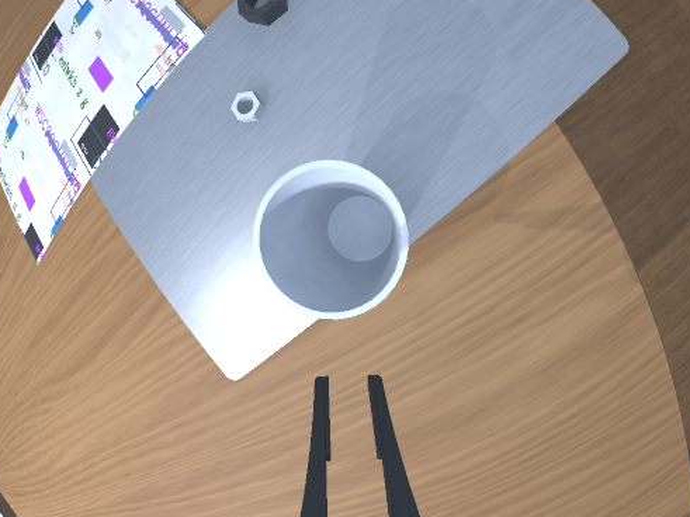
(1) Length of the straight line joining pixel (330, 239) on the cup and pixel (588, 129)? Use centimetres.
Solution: 99.4cm.
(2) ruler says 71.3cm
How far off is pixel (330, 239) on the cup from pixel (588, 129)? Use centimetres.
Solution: 71.3cm.
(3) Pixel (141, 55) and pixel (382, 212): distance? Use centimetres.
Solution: 17.5cm.
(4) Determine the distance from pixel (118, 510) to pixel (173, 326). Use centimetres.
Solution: 22.2cm.
